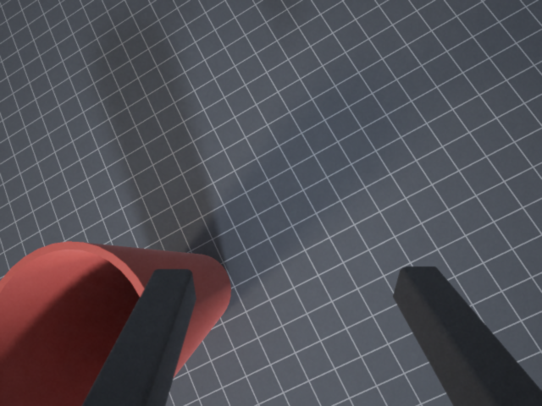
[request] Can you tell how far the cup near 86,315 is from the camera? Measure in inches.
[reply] 5.9in
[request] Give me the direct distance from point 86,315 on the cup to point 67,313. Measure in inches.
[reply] 0.5in
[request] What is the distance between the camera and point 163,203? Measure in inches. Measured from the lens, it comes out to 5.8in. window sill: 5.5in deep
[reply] 5.8in
